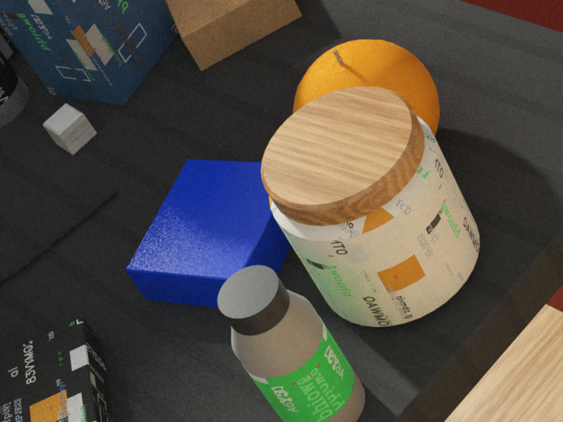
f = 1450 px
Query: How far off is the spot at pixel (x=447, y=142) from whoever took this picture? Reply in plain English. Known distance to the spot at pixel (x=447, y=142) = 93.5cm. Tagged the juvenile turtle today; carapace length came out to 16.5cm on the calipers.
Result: Relative to the camera, the spot at pixel (x=447, y=142) sits at a depth of 93.5cm.
